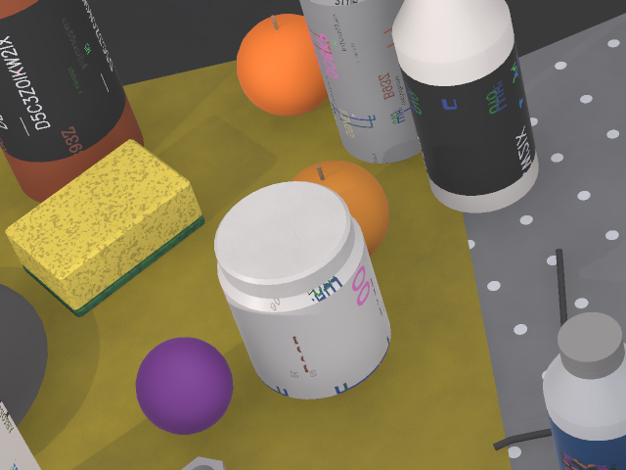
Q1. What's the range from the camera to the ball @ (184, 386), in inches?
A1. 36.5 inches

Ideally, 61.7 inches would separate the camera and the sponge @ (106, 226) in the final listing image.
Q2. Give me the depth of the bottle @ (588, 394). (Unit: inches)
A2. 31.8 inches

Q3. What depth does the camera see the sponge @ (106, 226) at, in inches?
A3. 41 inches

